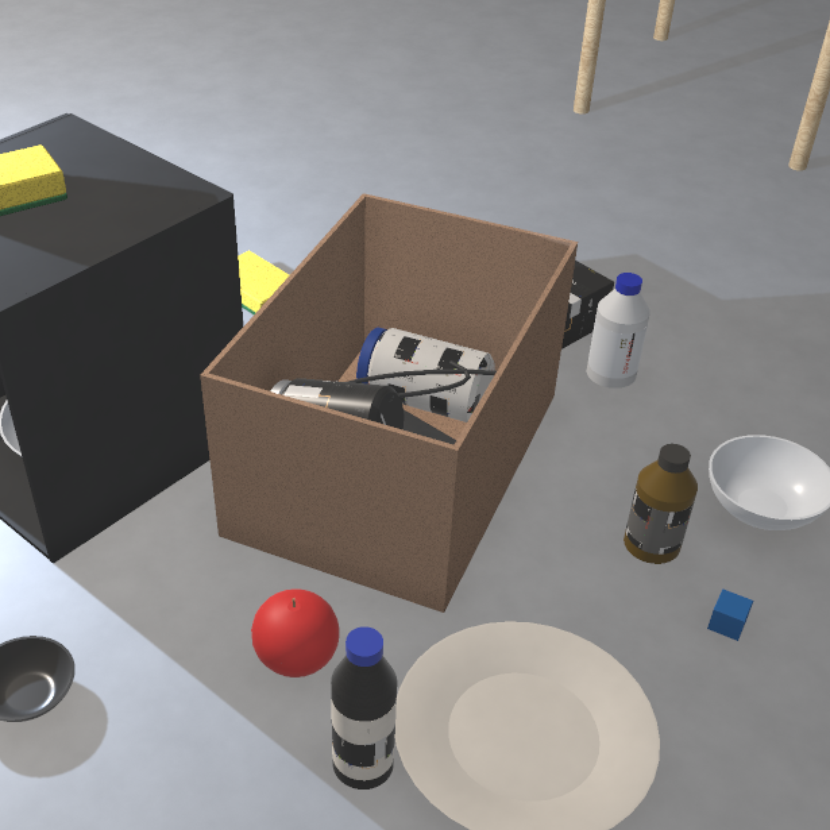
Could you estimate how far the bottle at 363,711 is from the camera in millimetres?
About 917 mm.

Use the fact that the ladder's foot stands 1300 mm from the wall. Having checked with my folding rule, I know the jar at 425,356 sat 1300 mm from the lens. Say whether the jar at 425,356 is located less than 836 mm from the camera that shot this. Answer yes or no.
No.

